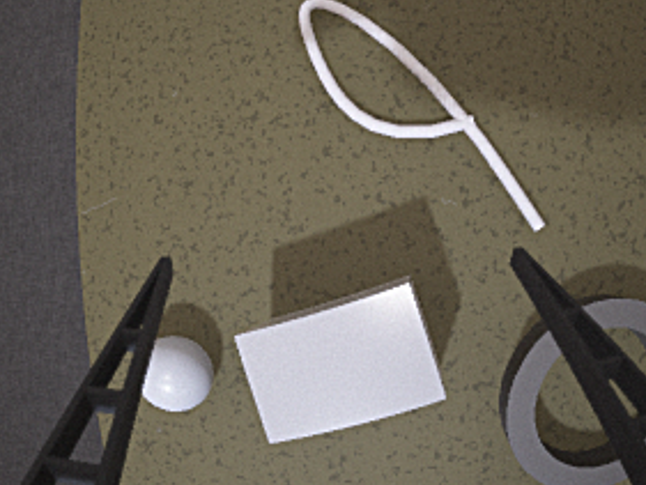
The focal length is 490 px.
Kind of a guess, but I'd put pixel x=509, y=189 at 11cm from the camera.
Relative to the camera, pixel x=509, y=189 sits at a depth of 24cm.
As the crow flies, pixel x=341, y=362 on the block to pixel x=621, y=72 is 22cm.
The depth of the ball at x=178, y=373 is 24cm.
